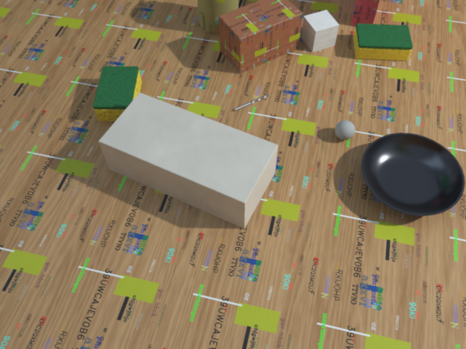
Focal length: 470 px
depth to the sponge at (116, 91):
73.3 centimeters
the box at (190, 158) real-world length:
23.2 centimeters
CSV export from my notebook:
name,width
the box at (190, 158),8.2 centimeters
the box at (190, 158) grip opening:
8.2 centimeters
